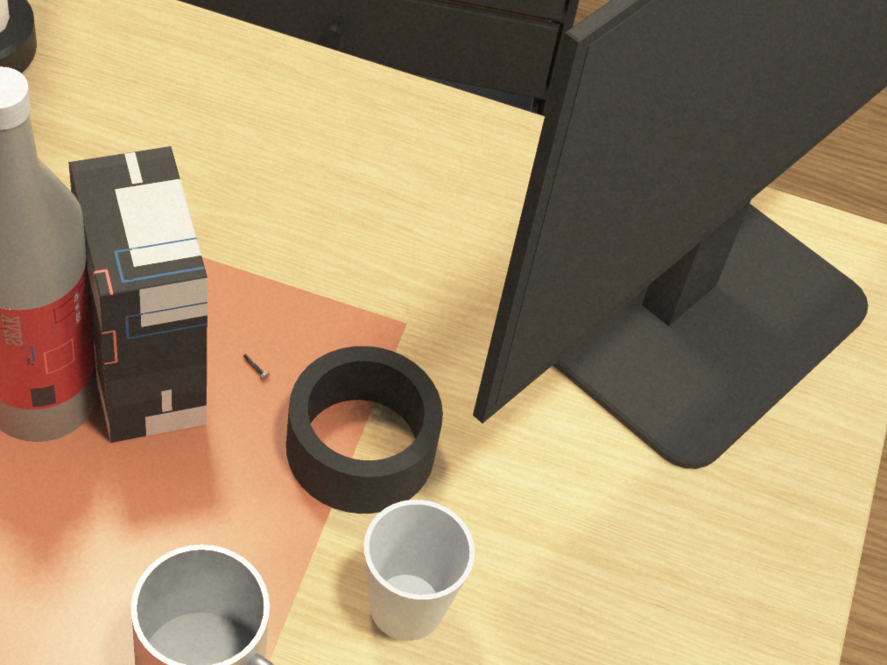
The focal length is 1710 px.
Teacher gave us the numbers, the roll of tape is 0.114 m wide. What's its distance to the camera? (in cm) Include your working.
Real size ≈ 11.4 cm (your figure)
Endpoints: (288, 420), (438, 439)
Apparent size = √((438 − 288)² + (439 − 420)²) = 151 px
Depth = focal length × real size ÷ apparent size = 1710 × 11.4 ÷ 151 = 129.1 cm
